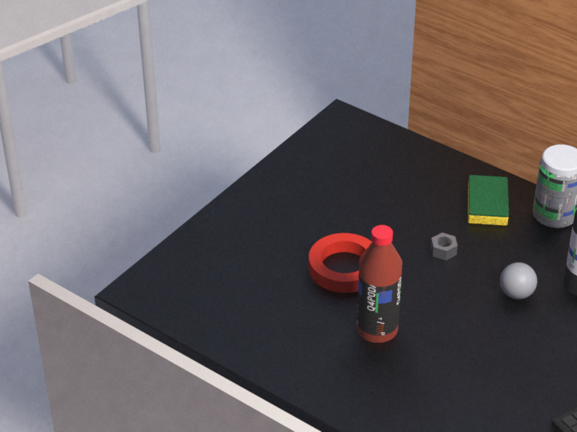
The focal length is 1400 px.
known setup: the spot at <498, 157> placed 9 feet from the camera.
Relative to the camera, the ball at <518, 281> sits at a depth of 6.9 feet.
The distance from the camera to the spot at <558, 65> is 8.3 feet.
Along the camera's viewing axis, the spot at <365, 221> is 7.4 feet out.
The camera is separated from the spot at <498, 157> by 9 feet.
